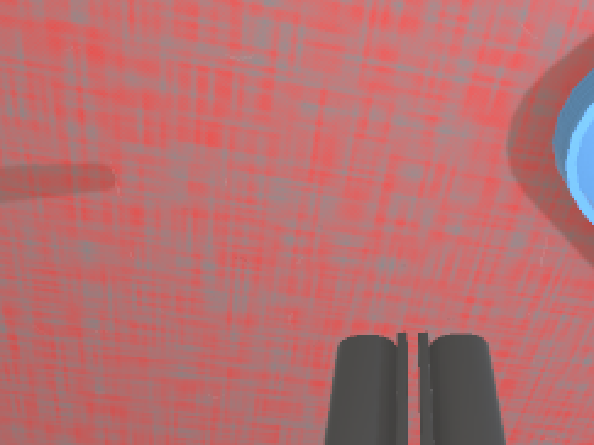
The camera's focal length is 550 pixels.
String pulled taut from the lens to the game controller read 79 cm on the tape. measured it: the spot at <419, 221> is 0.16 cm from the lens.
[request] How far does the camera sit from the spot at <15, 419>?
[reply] 29.2 cm
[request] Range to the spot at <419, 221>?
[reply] That 0.16 cm doesn't fit this picture. I'd estimate 20 cm.
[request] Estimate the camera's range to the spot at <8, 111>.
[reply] 20.1 cm
